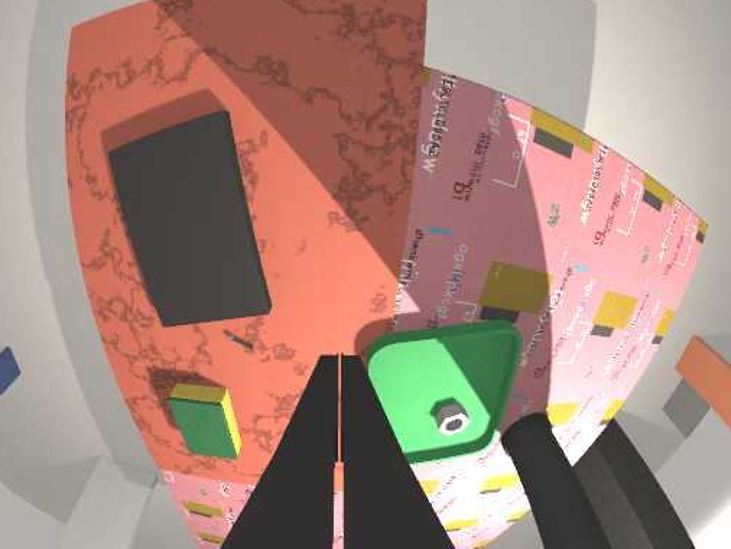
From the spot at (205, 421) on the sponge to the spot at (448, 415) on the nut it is 30.8 cm.
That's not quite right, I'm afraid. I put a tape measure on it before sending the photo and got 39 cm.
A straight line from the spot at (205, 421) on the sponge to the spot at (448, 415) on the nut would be 39 cm long.
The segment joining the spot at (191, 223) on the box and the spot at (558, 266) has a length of 49.4 cm.
